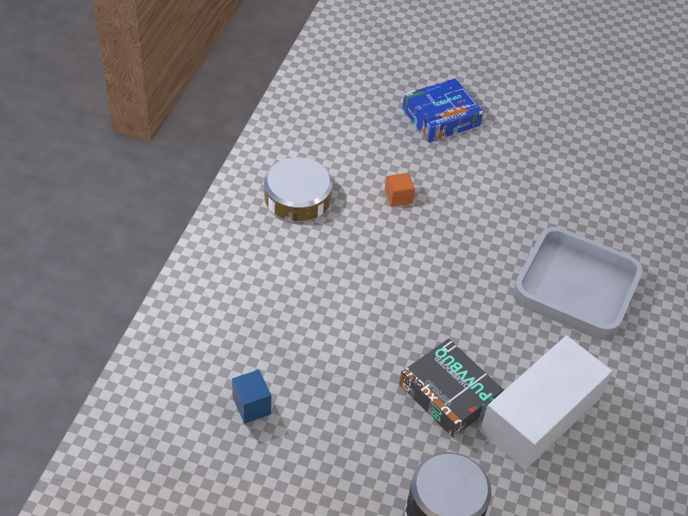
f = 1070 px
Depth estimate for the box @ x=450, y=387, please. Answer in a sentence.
That's 1152 millimeters.

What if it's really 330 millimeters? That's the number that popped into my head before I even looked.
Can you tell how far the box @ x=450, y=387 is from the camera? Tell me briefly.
Roughly 1152 millimeters from the viewpoint.

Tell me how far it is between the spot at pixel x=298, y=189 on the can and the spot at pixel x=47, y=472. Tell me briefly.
roughly 449 millimeters

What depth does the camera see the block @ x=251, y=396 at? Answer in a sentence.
That's 1117 millimeters.

